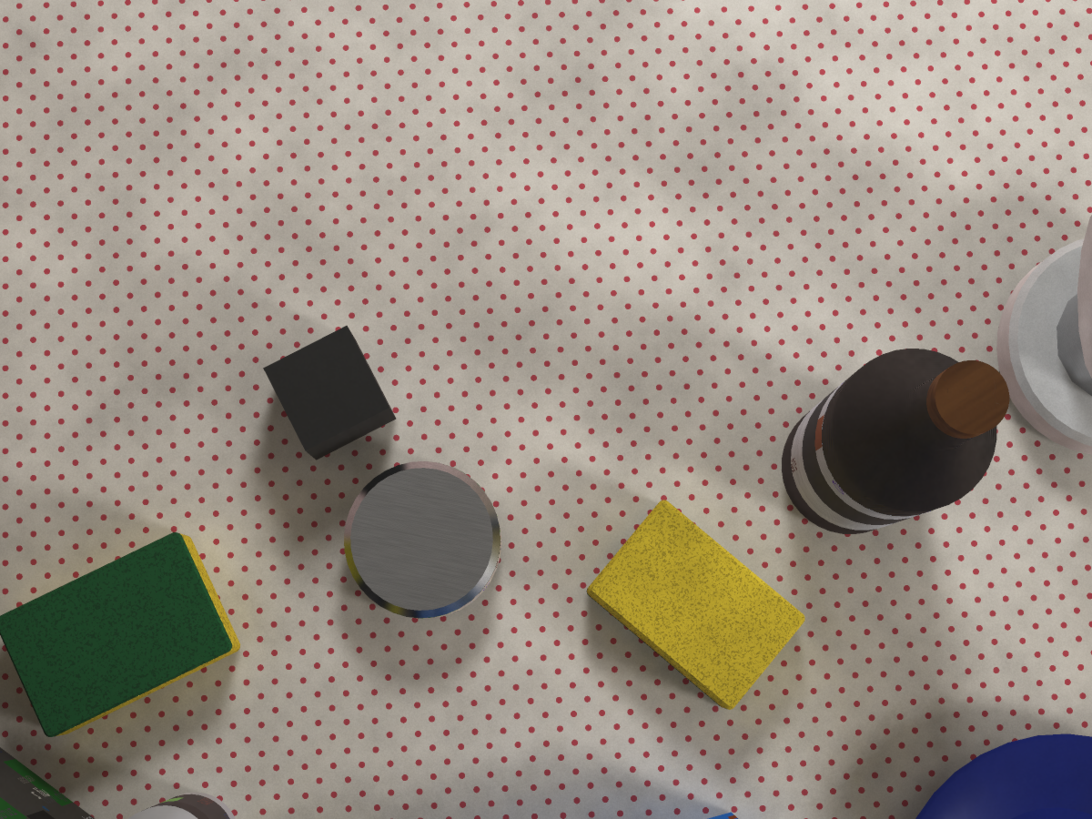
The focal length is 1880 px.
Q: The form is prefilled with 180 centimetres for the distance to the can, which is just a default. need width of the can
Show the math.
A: Depth ≈ 101.3 cm
Edge pixels: (344, 540), (500, 540)
Apparent span = 500 - 344 = 156 px
Actual span = depth × apparent span / focal length = 101.3 × 156 / 1880 = 8.4 cm
